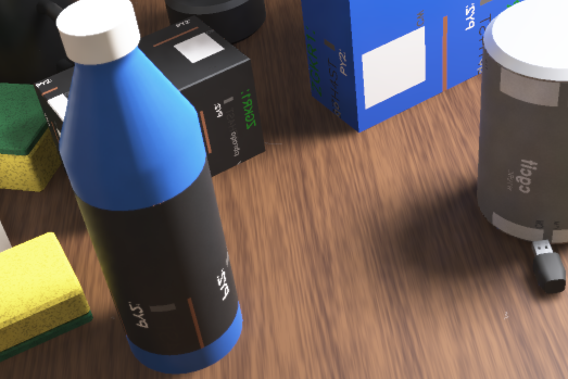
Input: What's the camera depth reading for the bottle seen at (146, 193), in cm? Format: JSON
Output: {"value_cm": 36.9}
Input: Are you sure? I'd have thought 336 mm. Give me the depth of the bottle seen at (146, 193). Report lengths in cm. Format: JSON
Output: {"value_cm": 36.9}
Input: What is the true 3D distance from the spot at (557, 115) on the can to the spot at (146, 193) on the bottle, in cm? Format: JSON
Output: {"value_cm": 19.5}
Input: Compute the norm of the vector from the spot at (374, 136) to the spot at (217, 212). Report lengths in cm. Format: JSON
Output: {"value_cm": 18.6}
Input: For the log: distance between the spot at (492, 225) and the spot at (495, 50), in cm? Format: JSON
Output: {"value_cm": 10.9}
